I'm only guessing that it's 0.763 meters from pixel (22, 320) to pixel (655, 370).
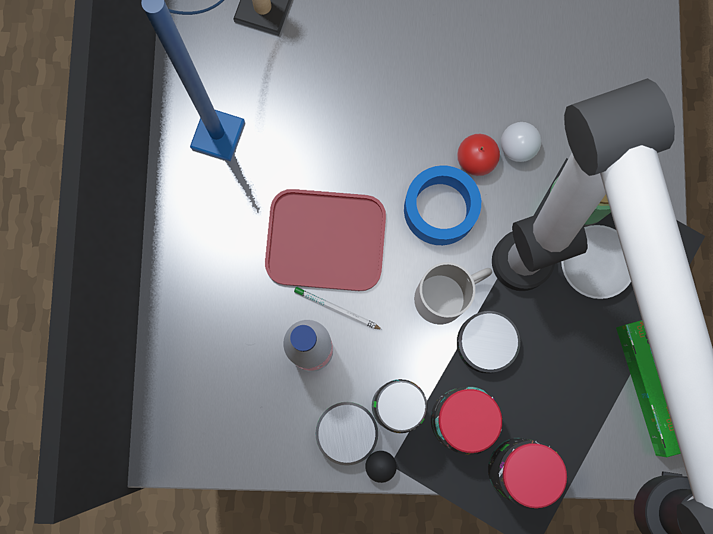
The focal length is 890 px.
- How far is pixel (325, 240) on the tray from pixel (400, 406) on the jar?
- 0.296 meters
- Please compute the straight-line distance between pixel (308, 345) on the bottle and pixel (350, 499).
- 1.177 meters
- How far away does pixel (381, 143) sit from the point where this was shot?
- 1.302 meters
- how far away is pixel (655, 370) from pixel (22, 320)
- 1.555 meters
